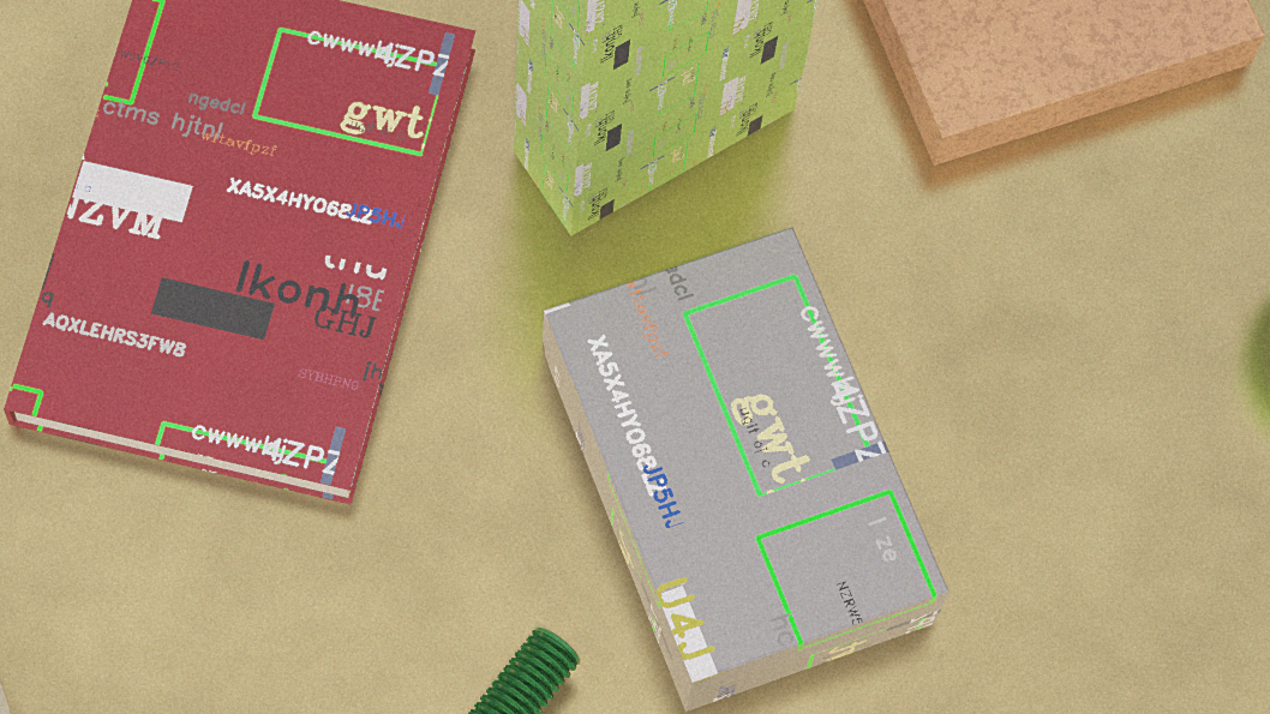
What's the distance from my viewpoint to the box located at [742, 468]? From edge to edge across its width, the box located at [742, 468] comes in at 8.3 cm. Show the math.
Physical size = 8.3 cm, as given
Endpoints: (609, 518), (872, 414)
Size in the image = √((872 - 609)² + (518 - 414)²) = 283 px
Focal length ≈ 3410 px
Distance = focal length × physical size / size in the image = 3410 × 8.3 / 283 = 100.0 cm
